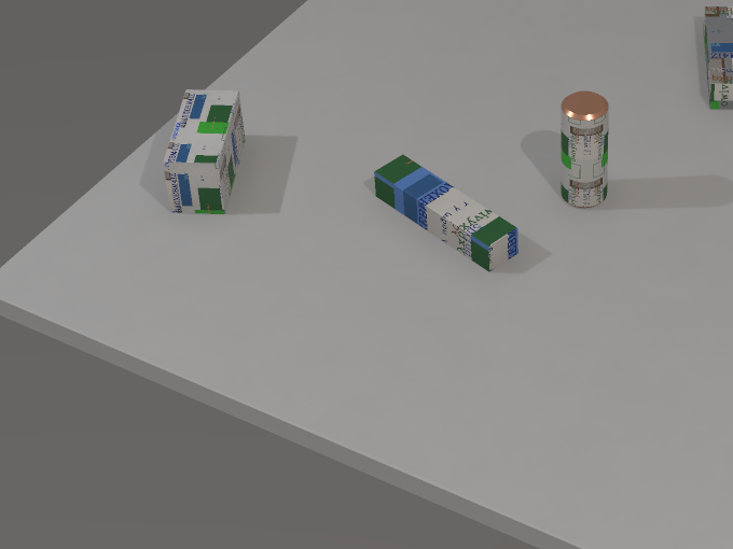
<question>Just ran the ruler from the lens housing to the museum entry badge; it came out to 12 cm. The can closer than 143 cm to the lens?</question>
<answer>No</answer>
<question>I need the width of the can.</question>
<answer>5 cm</answer>
